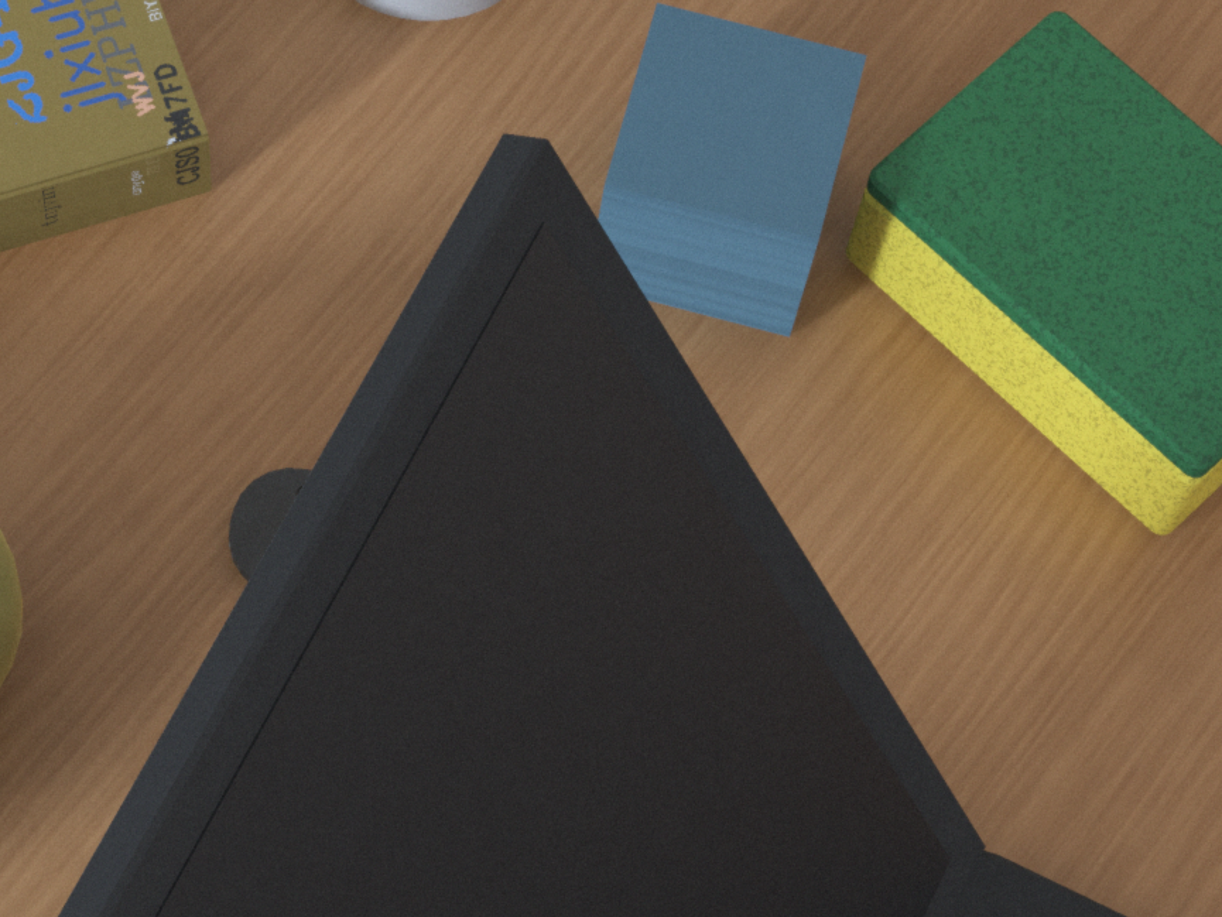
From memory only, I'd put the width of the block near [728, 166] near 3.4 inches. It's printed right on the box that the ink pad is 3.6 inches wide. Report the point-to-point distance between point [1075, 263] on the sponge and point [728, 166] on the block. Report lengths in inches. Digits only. 2.7
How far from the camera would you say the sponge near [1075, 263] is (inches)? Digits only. 27.1
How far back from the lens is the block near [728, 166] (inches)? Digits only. 27.1
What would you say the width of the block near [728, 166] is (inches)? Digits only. 1.6
